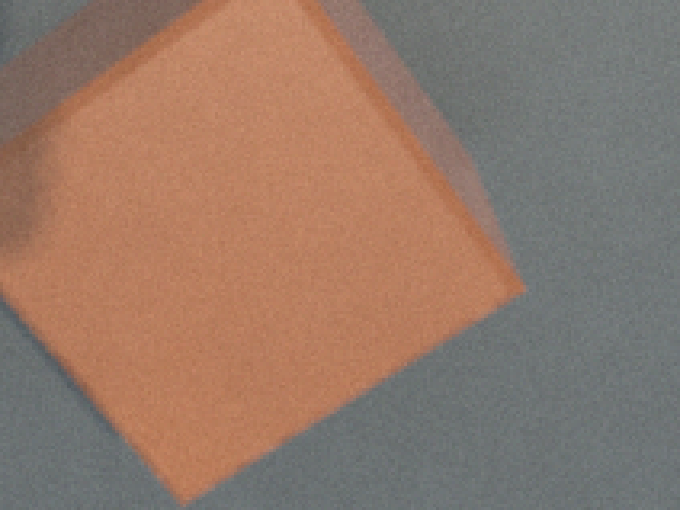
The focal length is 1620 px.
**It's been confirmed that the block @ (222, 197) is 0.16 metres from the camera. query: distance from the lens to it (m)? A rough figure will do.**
0.16 metres.

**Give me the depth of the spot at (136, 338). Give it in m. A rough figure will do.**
0.17 metres.

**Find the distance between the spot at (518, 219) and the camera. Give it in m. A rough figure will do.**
0.21 metres.

